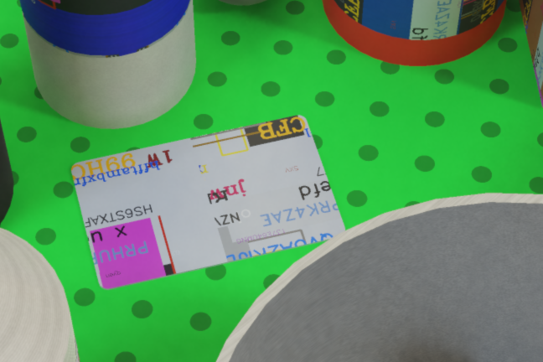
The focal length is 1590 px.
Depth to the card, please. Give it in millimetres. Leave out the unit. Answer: 552
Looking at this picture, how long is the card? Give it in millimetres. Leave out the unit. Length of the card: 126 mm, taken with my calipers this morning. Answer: 126
